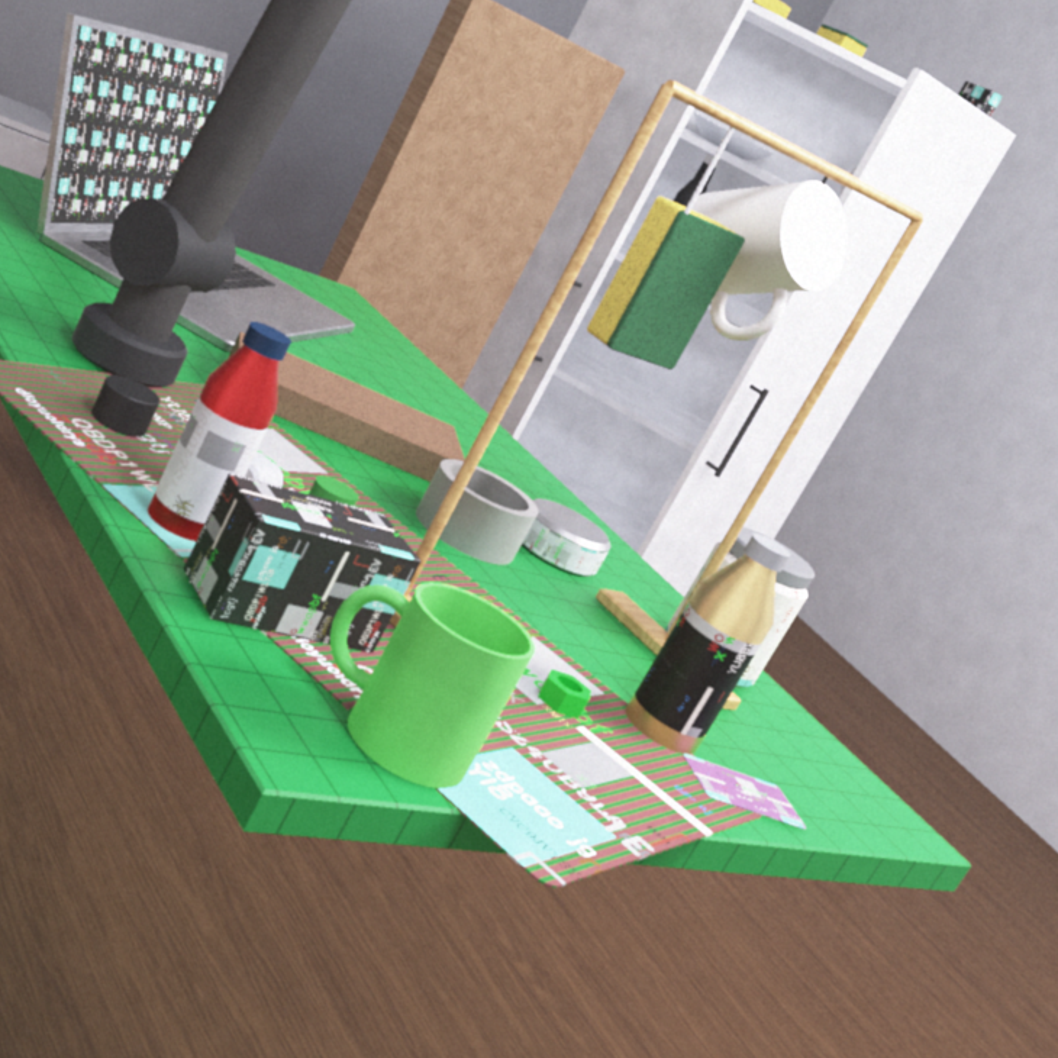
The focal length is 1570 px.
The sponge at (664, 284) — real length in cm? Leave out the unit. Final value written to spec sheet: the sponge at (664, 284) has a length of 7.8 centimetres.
7.8

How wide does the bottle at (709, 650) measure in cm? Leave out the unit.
4.2

